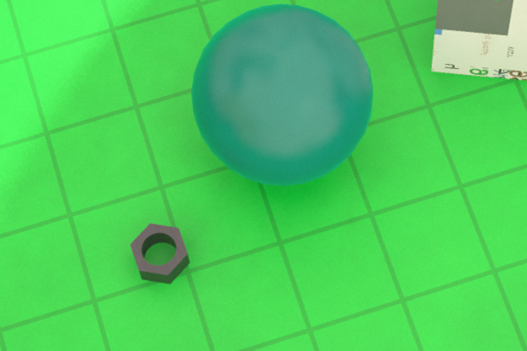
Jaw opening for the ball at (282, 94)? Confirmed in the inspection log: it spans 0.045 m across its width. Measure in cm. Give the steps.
Real size = 4.5 cm (from the question)
There's nothing to calculate: the width is 4.5 cm.
